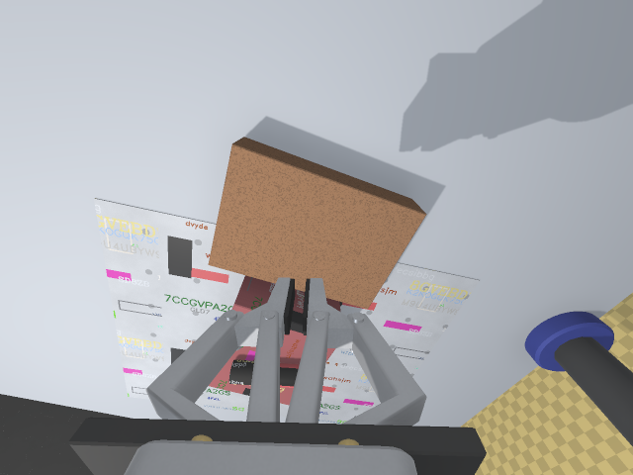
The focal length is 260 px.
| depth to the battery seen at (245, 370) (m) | 0.242 |
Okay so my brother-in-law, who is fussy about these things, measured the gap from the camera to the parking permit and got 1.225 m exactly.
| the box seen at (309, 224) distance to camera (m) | 0.215 |
